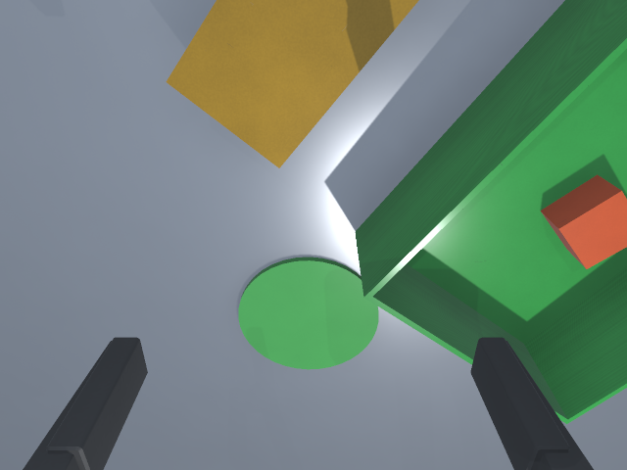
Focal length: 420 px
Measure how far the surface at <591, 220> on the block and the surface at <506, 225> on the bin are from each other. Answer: 3.9 cm.
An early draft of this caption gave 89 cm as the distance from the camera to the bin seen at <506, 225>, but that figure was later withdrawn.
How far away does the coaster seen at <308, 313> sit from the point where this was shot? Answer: 26.2 cm.
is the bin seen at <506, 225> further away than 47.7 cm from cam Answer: No.
